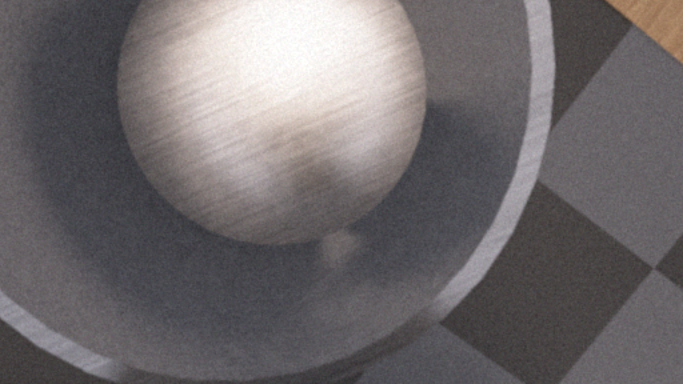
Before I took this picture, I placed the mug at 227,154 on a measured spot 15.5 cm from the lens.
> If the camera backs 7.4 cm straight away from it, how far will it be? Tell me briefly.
Going by the figure you gave, it's 22.9 cm.
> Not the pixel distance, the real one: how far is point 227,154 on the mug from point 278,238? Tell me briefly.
Point 227,154 on the mug and point 278,238 are 2.7 cm apart.
